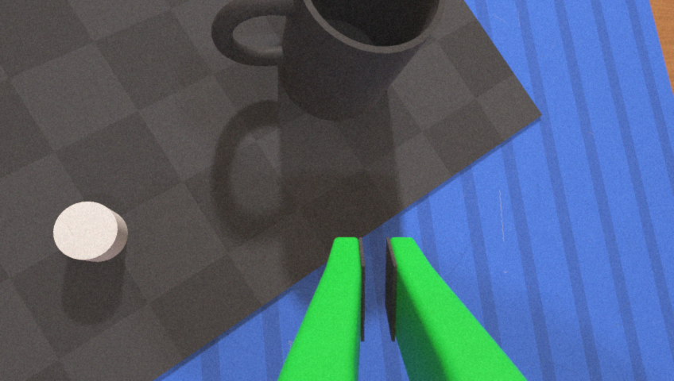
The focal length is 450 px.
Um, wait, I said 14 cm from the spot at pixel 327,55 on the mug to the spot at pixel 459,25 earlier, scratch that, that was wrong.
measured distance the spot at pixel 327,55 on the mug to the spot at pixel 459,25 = 14.3 cm
